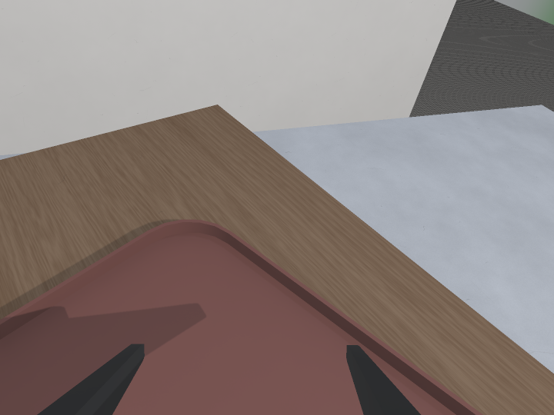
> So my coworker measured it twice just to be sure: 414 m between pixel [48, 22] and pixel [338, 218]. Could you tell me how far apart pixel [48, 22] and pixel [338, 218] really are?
It looks closer to 414 millimeters, so I'd double-check that 414 m.
